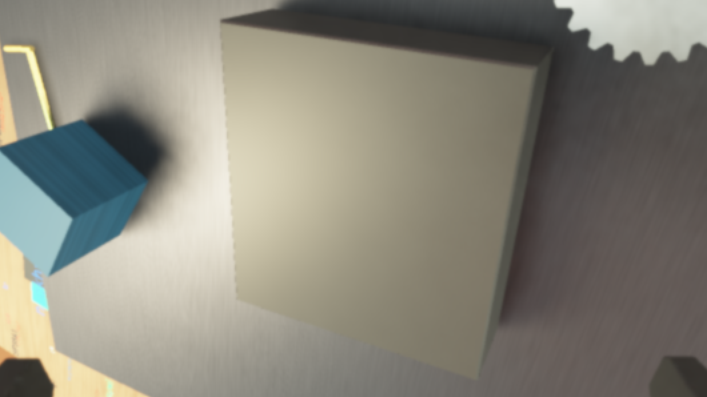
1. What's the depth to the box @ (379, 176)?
about 18.6 cm
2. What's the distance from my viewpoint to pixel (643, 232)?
about 18.9 cm
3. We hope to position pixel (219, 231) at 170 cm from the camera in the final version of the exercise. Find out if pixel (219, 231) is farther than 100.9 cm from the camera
no
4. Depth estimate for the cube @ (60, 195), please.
about 24.9 cm
